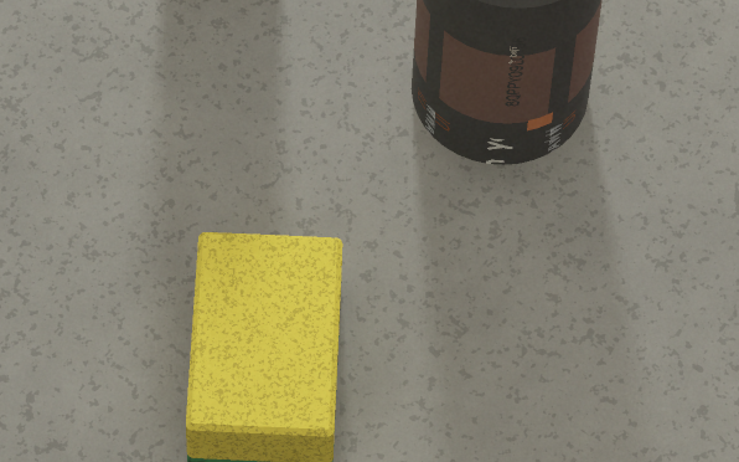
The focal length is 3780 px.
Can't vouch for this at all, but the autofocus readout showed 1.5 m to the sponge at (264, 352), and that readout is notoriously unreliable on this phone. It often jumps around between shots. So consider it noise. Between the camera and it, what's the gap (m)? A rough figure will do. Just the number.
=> 1.4
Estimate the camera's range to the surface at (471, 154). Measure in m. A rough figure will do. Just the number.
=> 1.5
